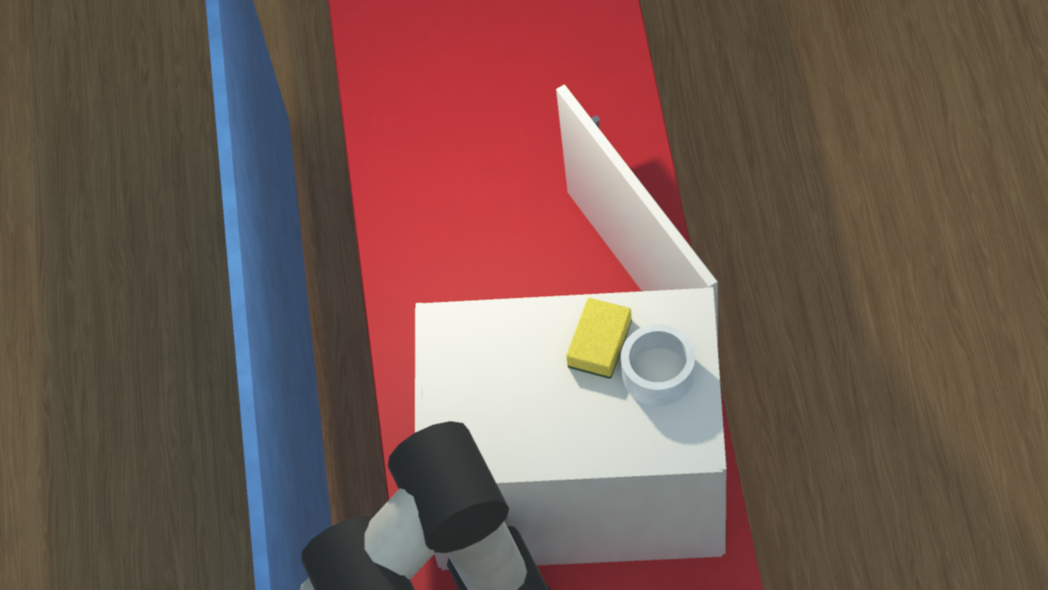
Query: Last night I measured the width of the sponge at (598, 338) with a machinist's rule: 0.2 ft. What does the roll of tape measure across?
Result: 0.3 ft.
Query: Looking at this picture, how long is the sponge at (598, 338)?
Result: 0.3 ft.
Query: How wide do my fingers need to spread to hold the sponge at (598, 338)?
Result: 0.2 ft.
